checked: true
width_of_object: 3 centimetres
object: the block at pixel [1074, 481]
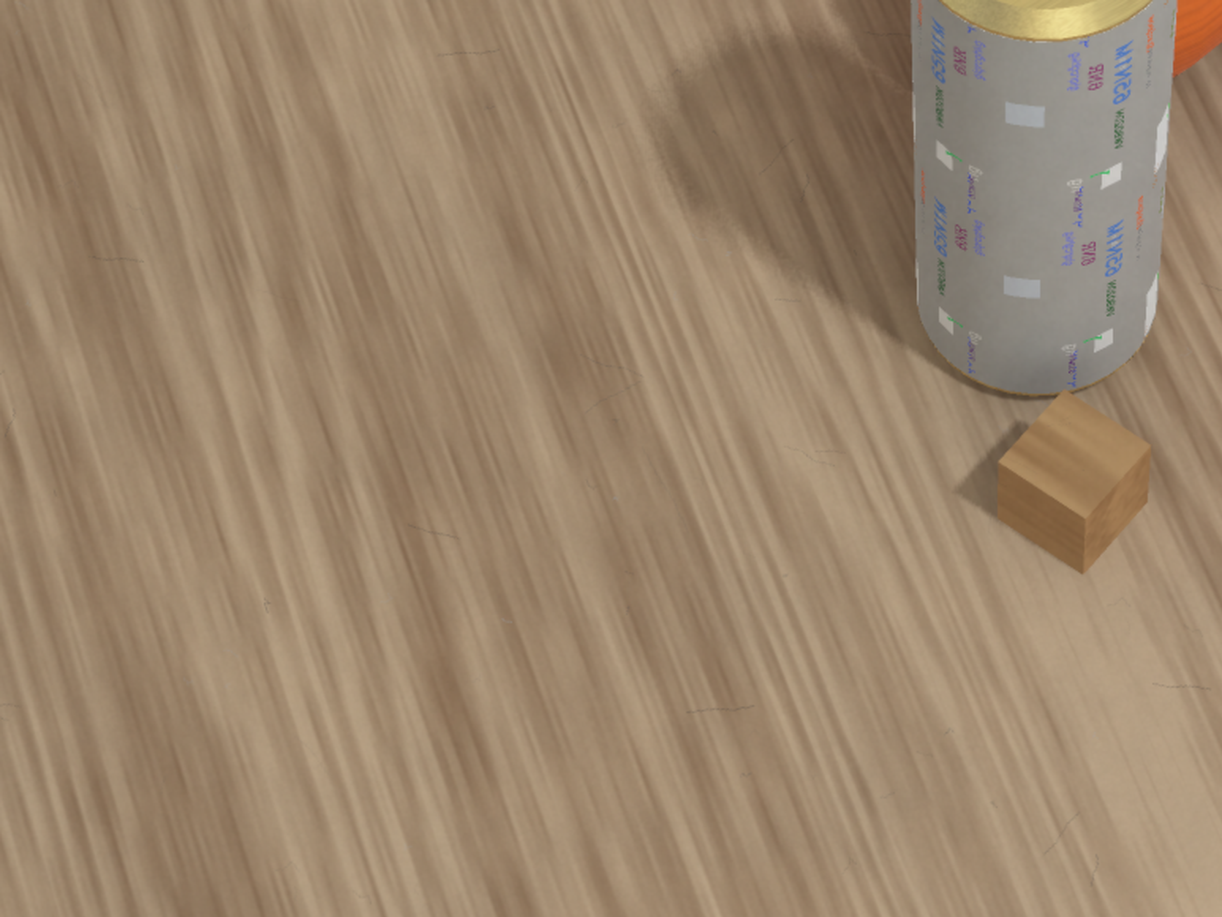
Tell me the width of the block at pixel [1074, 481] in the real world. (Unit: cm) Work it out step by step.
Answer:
Actual span = 3.0 cm (given)
There's nothing to calculate: the width is 3.0 cm.
